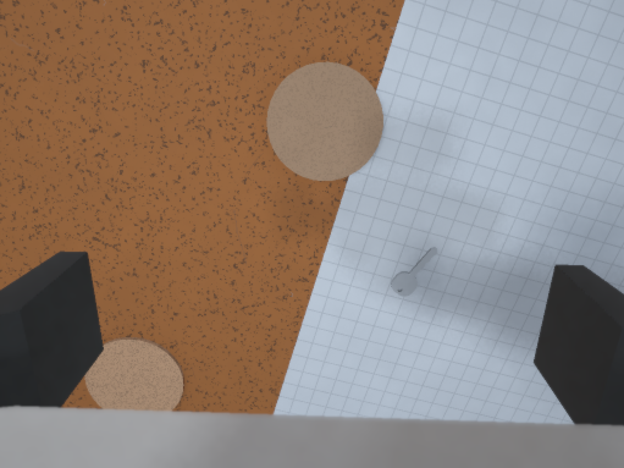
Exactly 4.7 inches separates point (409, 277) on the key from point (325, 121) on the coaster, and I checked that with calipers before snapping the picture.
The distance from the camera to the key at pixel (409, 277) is 12.7 inches.
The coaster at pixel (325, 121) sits 11.3 inches from the camera.
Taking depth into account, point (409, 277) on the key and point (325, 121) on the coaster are 4.7 inches apart.
